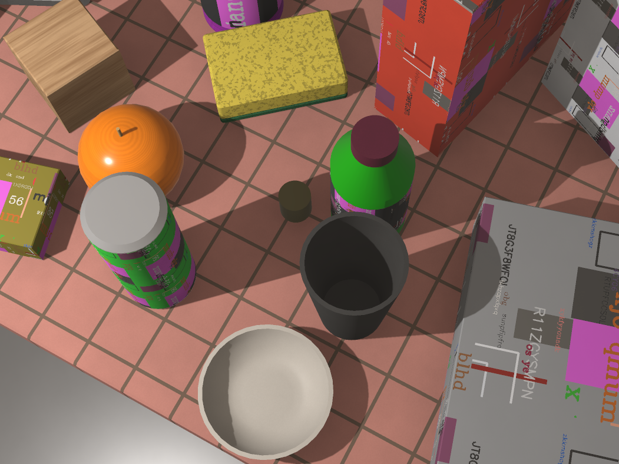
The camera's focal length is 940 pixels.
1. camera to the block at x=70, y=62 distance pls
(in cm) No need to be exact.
68cm
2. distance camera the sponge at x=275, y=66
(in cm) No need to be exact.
72cm
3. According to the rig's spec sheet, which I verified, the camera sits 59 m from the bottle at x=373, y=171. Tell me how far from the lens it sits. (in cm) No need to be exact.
It looks closer to 59cm, so I'd double-check that 59 m.
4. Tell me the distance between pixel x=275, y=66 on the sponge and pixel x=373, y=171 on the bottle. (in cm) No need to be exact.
16cm
